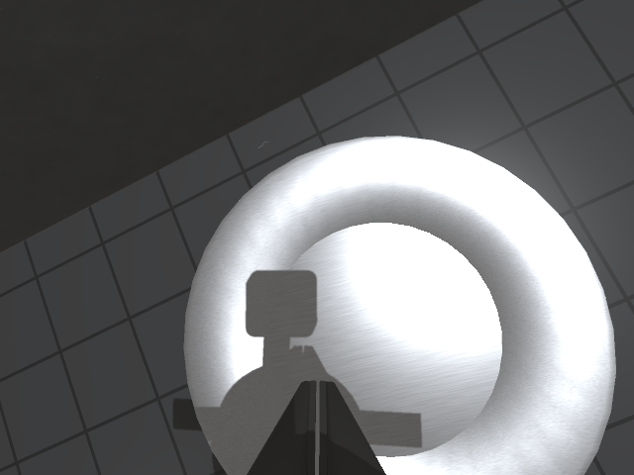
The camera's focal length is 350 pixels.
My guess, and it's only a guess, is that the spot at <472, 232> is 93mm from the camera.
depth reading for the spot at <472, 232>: 190mm
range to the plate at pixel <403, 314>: 195mm
